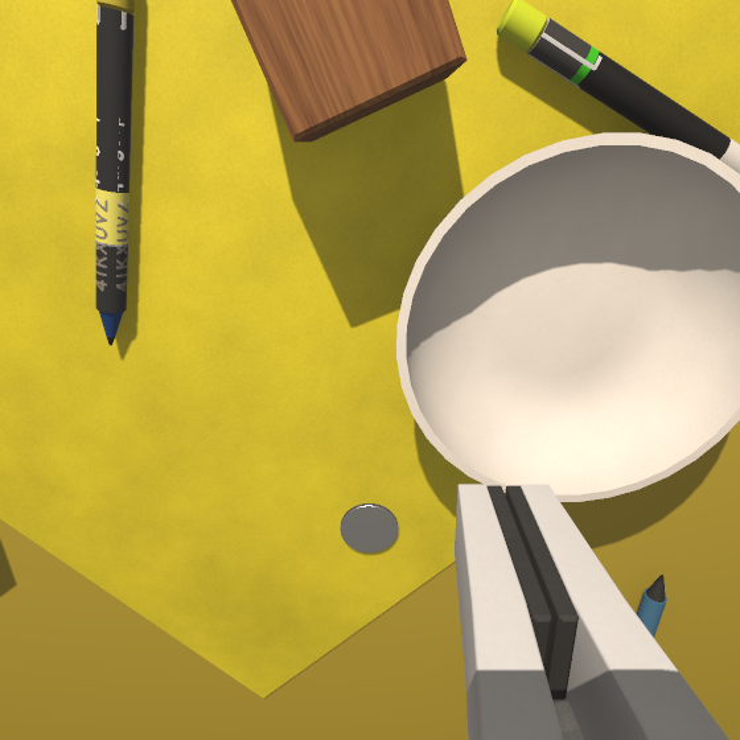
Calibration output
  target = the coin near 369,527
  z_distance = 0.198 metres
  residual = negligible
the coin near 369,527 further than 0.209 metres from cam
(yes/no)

No

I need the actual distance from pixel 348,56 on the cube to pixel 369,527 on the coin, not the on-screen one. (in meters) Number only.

0.148

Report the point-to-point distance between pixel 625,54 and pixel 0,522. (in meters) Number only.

0.249

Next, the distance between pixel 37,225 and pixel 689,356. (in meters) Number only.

0.194

